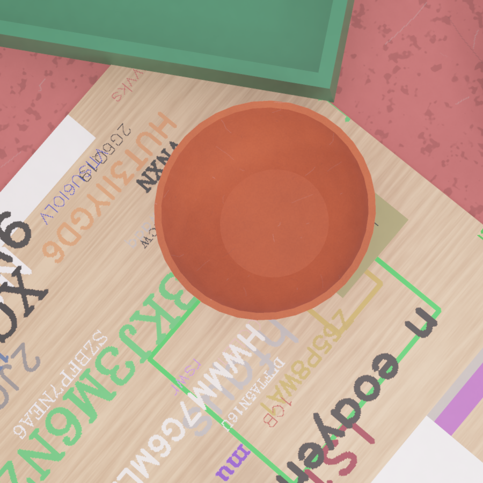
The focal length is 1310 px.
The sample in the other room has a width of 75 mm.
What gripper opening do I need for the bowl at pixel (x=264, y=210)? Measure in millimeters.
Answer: Roughly 92 mm.
